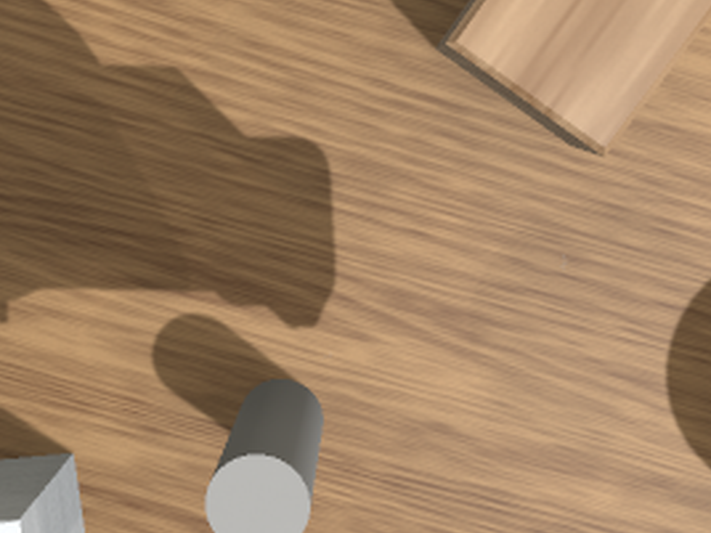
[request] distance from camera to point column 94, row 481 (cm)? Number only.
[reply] 25.5
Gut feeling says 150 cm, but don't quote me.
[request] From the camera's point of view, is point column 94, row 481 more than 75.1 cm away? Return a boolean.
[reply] False
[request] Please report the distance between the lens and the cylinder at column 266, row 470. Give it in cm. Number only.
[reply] 20
